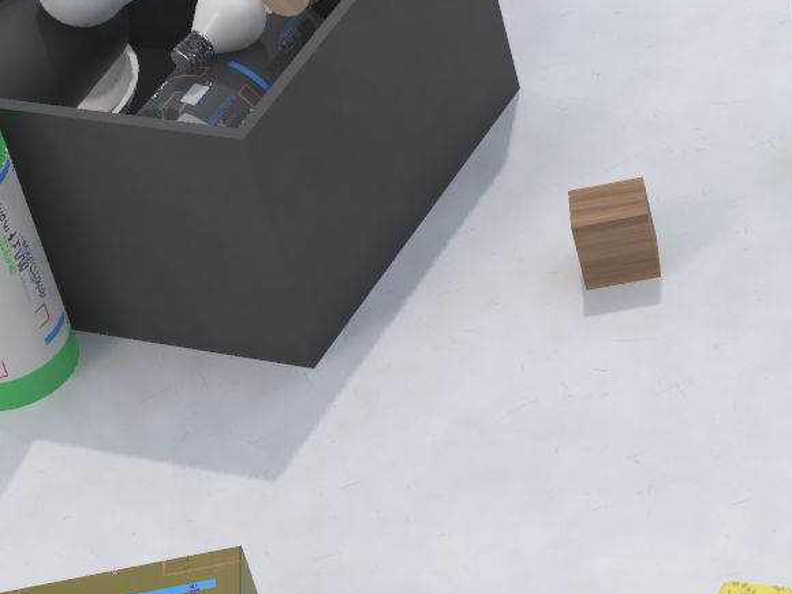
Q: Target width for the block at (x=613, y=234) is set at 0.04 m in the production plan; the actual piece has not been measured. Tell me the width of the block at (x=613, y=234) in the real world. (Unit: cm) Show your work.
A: Depth ≈ 149.8 cm
Edges: (575, 241), (653, 226)
Size in pixels = sqrt((653 - 575)^2 + (241 - 226)^2) = 79 px
Focal length ≈ 3620 px
Actual size = depth * size in pixels / focal length = 149.8 * 79 / 3620 = 3.3 cm
